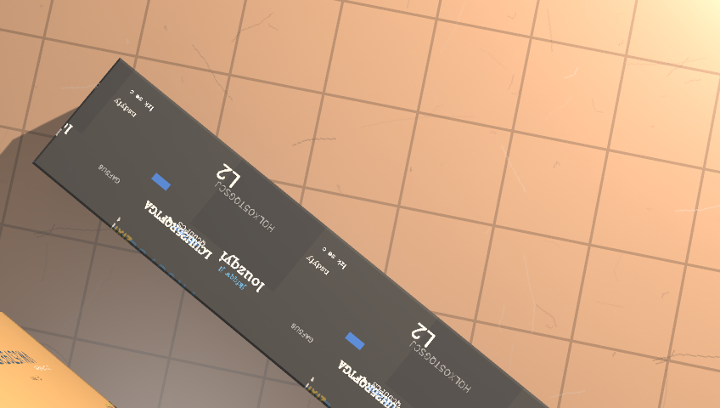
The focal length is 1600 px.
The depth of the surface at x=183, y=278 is 0.51 m.
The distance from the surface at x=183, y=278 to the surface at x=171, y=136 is 0.046 m.
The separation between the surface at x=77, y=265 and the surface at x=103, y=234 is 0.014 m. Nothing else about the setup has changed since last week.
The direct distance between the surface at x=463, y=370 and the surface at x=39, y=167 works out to 0.153 m.
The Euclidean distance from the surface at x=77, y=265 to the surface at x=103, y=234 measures 0.014 m.
